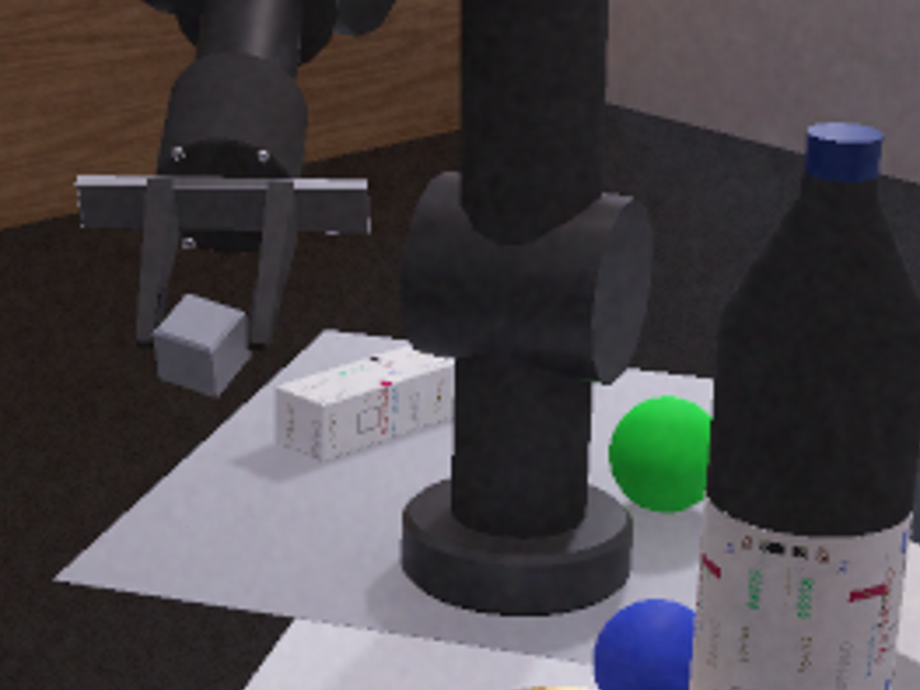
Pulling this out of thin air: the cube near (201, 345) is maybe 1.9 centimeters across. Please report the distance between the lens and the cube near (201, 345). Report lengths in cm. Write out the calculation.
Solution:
Physical size ≈ 3.3 cm
Endpoints: (159, 329), (241, 359)
Apparent size = √((241 − 159)² + (359 − 329)²) = 87 px
Focal length ≈ 2460 px
Depth = focal length × physical size / apparent size = 2460 × 3.3 / 87 = 93.3 cm
